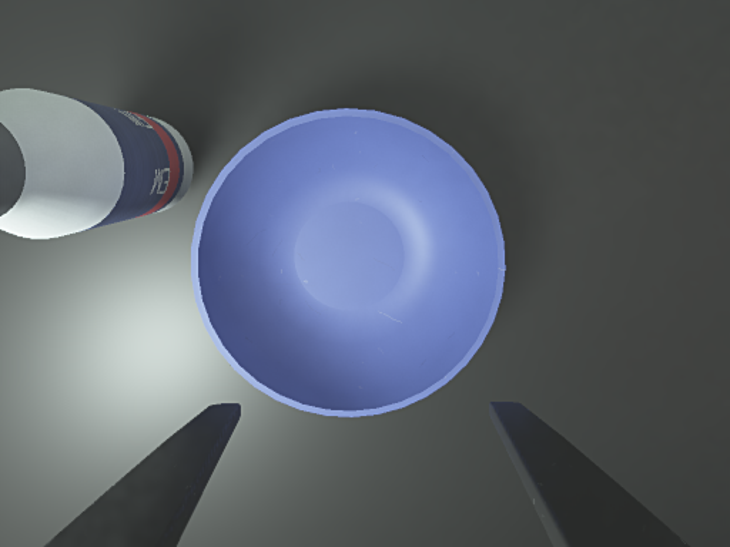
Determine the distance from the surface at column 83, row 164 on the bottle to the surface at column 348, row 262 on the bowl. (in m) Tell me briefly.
Looks like 0.136 metres.

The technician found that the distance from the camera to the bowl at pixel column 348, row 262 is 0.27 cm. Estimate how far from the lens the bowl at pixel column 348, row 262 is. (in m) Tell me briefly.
I think there's been a mix-up: it looks like 0.269 metres, not 0.27 cm.

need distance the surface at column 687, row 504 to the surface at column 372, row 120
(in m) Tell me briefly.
0.283 metres

